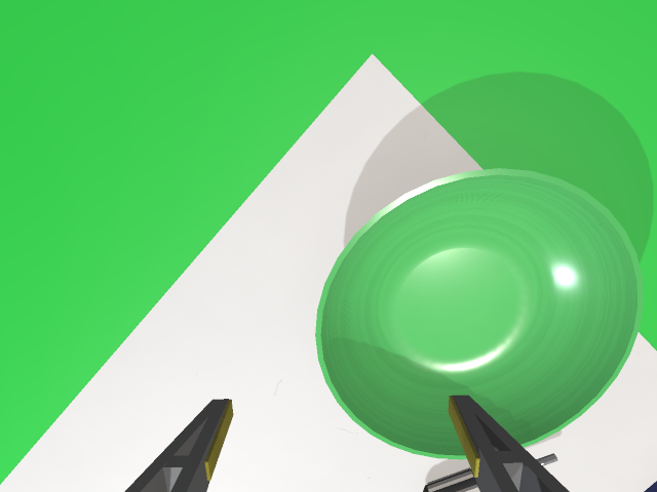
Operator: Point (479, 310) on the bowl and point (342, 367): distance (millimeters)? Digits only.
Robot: 93
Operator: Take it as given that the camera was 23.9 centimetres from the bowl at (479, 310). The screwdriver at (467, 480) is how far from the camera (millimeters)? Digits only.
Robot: 270
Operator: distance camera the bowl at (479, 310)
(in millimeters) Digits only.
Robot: 239
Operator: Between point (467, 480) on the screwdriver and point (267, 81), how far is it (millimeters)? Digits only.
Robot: 283
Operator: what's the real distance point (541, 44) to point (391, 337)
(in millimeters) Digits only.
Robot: 178
